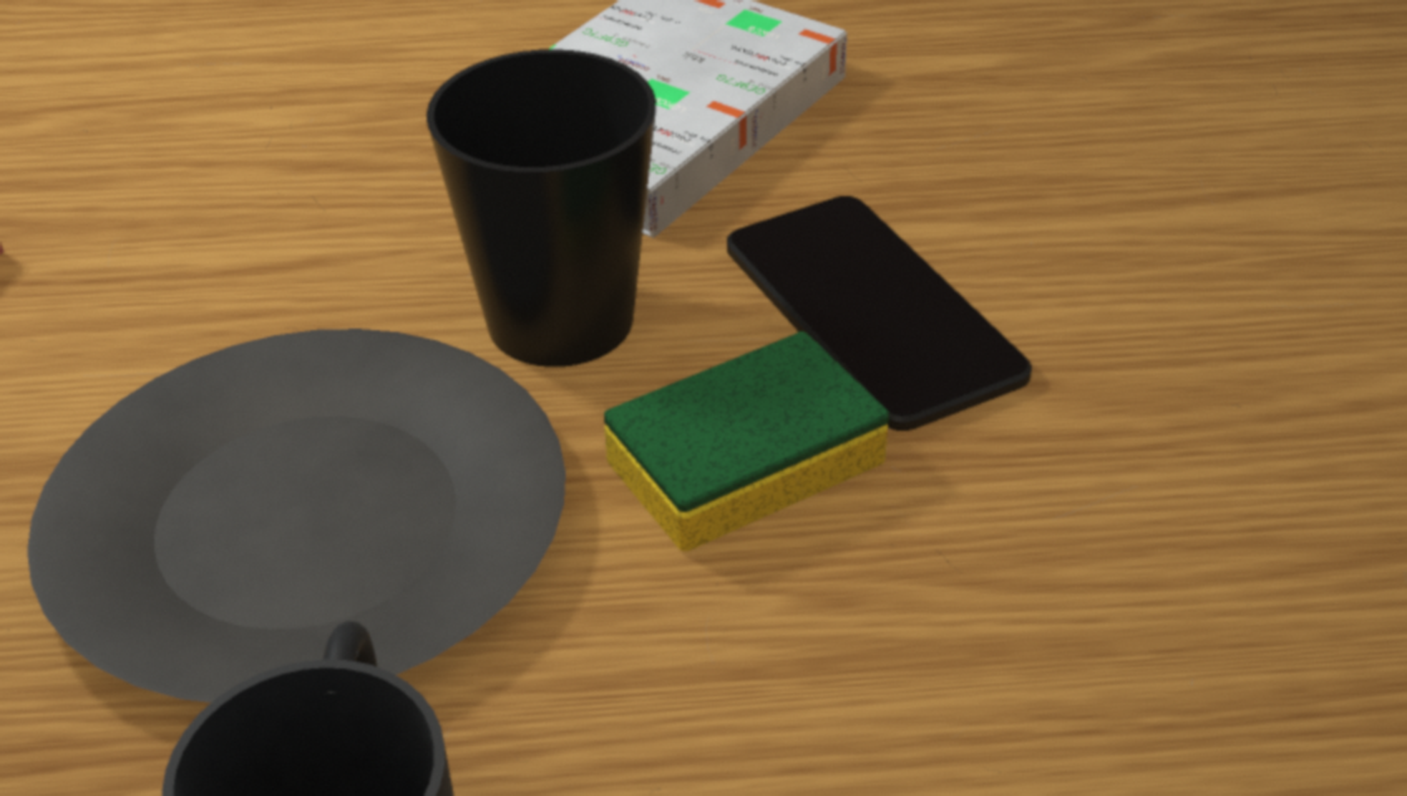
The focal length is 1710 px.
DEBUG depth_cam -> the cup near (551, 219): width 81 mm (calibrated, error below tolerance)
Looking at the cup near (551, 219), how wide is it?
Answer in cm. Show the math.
Physical span ≈ 8.1 cm (as stated)
There's nothing to calculate: the width is 8.1 cm.
